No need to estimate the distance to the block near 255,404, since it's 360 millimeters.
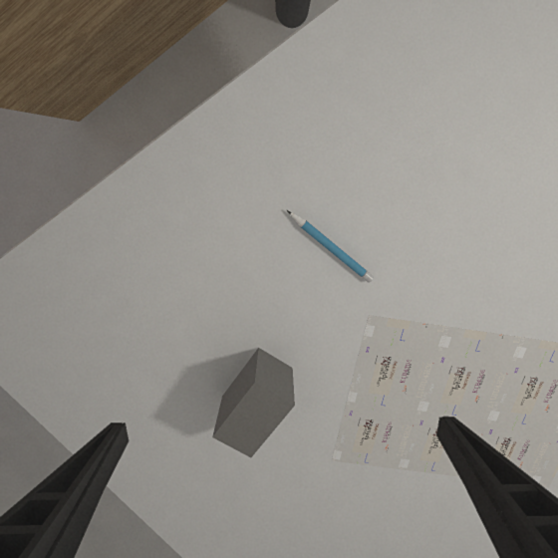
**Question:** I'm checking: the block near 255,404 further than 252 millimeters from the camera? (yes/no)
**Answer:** yes

